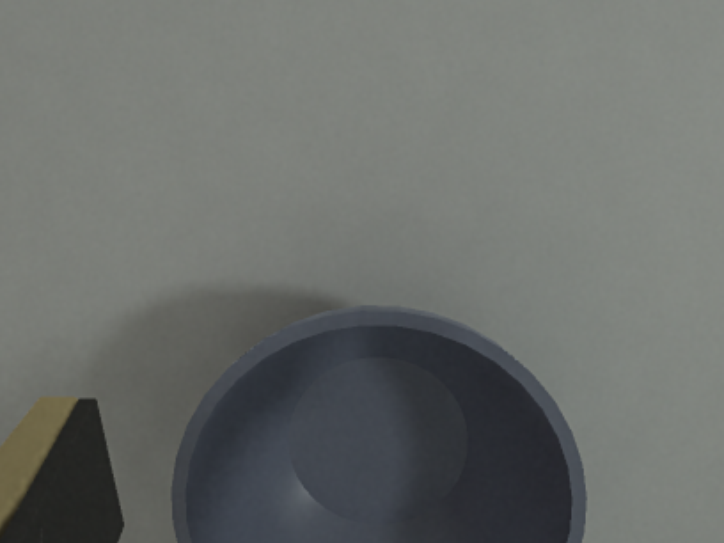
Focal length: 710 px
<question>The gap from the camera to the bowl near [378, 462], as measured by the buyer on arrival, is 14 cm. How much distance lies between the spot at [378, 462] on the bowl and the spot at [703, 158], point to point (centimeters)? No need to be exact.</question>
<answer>8</answer>
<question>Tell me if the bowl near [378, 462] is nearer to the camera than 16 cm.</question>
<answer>yep</answer>
